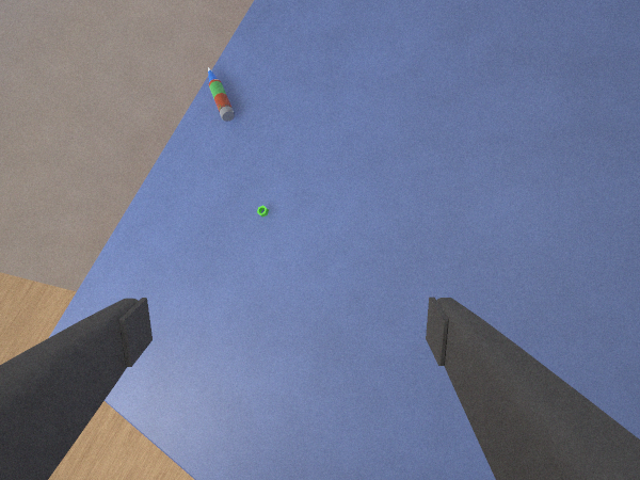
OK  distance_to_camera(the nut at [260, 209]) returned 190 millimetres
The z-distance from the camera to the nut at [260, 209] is 190 millimetres.
